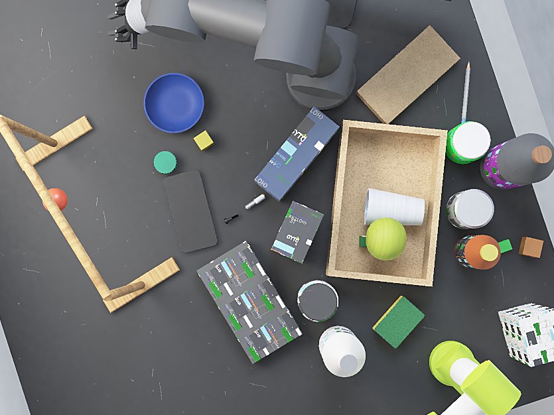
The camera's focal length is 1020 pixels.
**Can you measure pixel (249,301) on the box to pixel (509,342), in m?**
0.51 metres

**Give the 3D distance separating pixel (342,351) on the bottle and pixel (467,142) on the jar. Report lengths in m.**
0.47 metres

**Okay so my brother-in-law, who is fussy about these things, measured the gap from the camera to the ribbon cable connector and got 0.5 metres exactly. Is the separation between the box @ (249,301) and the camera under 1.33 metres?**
nope

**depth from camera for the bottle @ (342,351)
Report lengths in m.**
1.78 metres

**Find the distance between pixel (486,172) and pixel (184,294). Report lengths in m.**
0.64 metres

